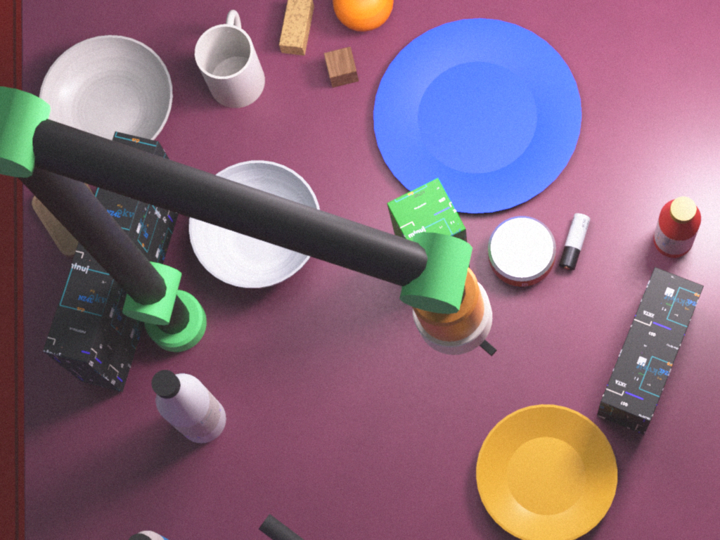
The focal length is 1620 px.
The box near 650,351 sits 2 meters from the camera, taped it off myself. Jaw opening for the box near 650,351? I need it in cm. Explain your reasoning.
Depth ≈ 200.0 cm, as given
Edge pixels: (625, 340), (674, 360)
Apparent size = √((674 − 625)² + (360 − 340)²) = 53 px
Physical size = depth × apparent size ÷ focal length = 200.0 × 53 ÷ 1620 = 6.5 cm
